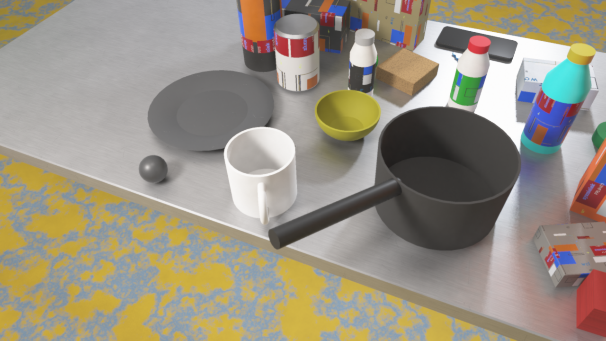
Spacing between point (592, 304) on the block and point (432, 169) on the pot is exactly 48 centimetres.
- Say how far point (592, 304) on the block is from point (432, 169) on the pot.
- 48 centimetres.
